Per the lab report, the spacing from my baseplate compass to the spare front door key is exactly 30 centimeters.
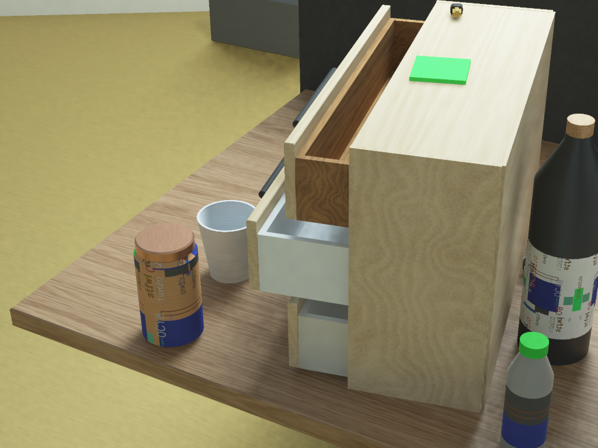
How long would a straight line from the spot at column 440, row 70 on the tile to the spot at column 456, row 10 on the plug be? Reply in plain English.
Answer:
roughly 18.7 centimeters
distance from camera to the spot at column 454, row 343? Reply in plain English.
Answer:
Around 122.5 centimeters.
